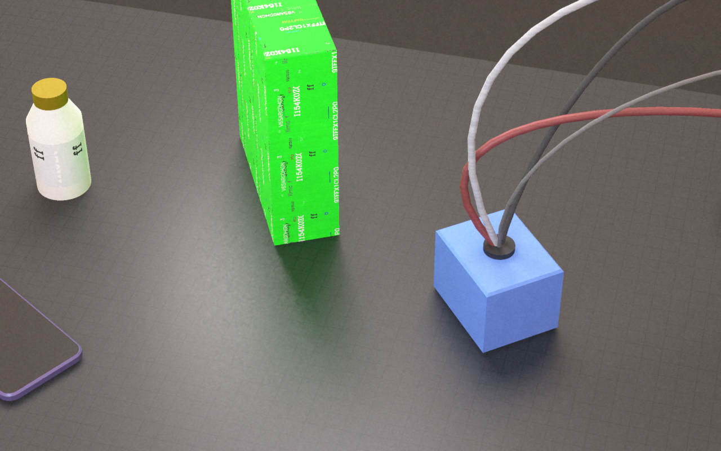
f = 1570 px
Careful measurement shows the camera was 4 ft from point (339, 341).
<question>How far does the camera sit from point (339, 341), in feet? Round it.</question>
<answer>4 ft</answer>
